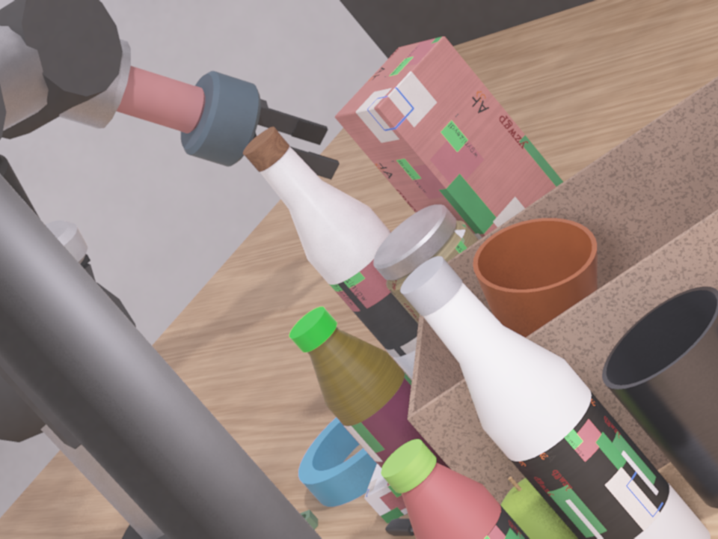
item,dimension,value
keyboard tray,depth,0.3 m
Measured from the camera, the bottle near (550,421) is 1.46 m away.
